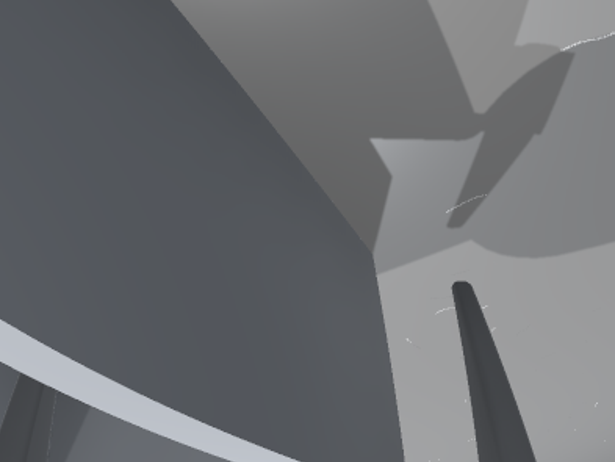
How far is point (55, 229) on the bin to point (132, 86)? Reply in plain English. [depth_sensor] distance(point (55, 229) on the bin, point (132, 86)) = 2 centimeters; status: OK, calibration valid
Between point (55, 229) on the bin and point (132, 86), the distance is 2 centimeters.
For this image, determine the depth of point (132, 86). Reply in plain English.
Seen from the camera, point (132, 86) lies at a depth of 4.6 centimeters.
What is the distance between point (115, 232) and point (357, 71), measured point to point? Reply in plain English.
The direct distance between point (115, 232) and point (357, 71) works out to 4.7 centimeters.
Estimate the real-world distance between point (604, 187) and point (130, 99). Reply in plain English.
The vector from point (604, 187) to point (130, 99) has a length of 9.4 centimeters.
